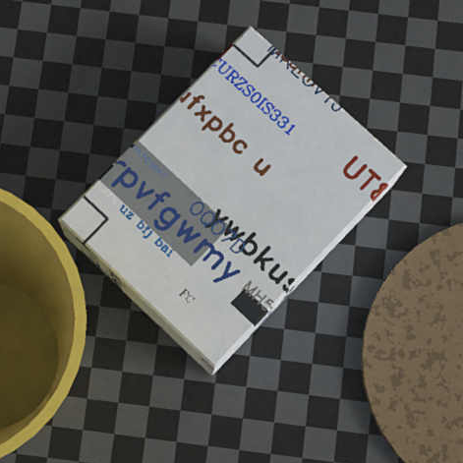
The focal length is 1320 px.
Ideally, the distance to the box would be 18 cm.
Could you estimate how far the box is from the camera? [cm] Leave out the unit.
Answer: 41.2
